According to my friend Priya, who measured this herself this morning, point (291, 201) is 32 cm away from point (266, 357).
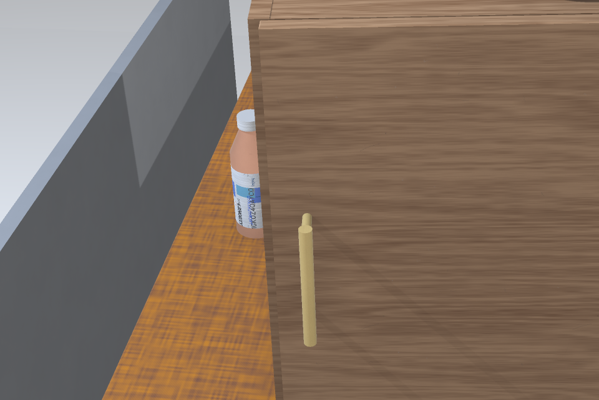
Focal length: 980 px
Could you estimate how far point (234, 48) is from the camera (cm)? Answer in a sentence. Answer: The camera is 360.7 cm from point (234, 48).
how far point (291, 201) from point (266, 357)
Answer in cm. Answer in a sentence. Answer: It's 32 cm.
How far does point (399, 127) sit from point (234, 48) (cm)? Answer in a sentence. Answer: It comes to 288.8 cm.
